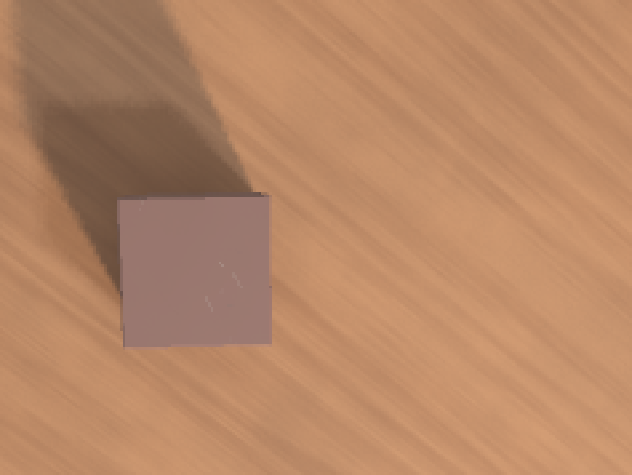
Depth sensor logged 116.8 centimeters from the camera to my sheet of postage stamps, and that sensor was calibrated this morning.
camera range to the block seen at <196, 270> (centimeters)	17.4
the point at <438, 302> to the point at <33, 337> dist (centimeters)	13.4
